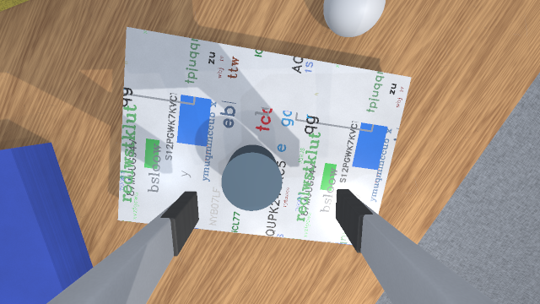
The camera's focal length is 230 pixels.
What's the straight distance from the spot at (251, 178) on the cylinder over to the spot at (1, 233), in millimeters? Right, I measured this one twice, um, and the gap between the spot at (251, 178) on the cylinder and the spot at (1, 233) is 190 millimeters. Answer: 190 millimeters
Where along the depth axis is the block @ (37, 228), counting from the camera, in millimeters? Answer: 166 millimeters
